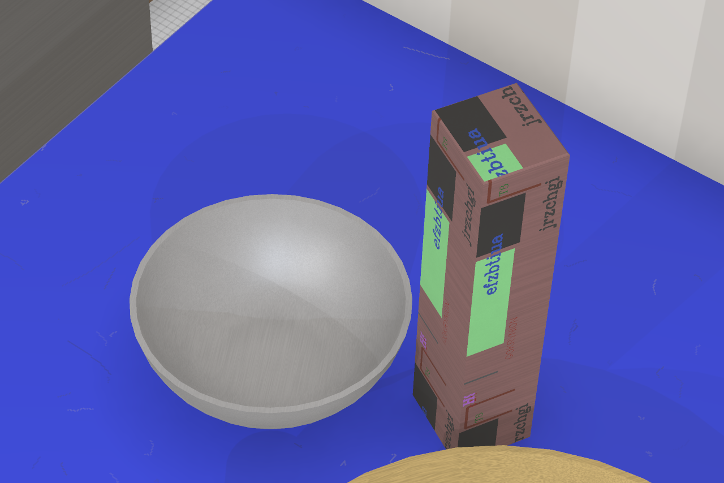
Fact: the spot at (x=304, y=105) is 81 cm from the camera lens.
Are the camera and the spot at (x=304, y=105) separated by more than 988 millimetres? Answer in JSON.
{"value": false}
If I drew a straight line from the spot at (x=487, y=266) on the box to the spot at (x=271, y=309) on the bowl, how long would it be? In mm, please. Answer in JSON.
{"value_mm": 134}
